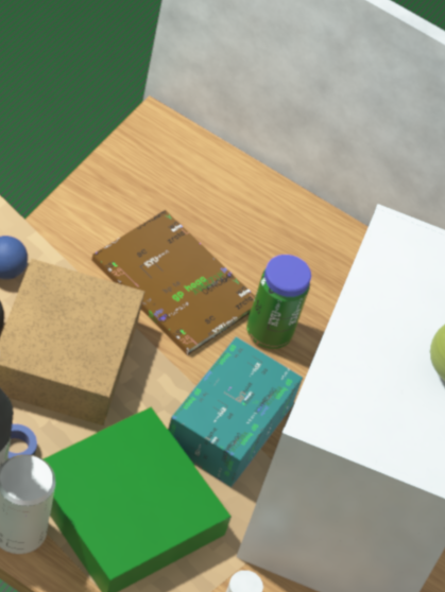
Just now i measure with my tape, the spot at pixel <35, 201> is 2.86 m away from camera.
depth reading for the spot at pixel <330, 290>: 1.87 m
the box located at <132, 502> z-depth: 1.63 m
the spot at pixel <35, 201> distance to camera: 2.86 m
